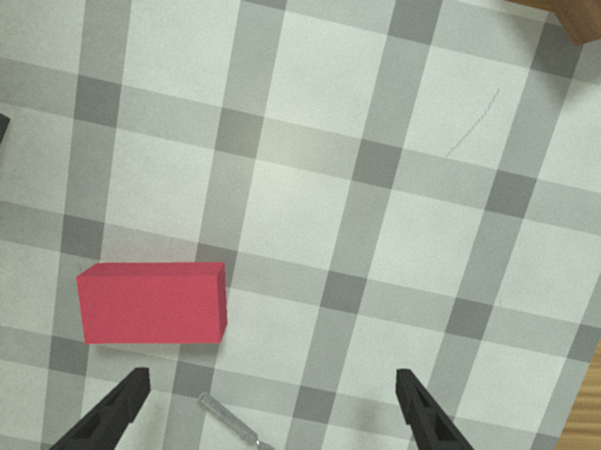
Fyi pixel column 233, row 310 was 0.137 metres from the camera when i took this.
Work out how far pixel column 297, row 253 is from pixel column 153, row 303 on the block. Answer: The Euclidean distance from pixel column 153, row 303 on the block to pixel column 297, row 253 measures 0.044 metres.
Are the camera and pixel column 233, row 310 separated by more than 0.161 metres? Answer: no
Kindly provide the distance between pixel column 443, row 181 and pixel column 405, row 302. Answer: Measured point to point, pixel column 443, row 181 and pixel column 405, row 302 are 0.039 metres apart.
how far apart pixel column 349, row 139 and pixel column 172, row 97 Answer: As the crow flies, pixel column 349, row 139 to pixel column 172, row 97 is 0.052 metres.
